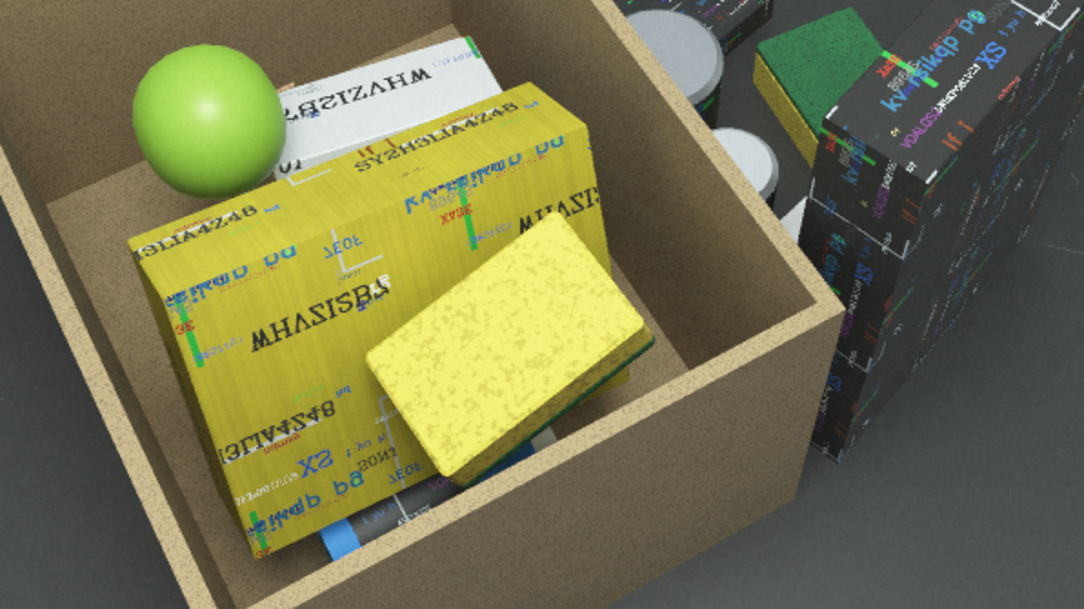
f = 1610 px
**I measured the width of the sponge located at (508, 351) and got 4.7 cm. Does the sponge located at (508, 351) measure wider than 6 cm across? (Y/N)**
N

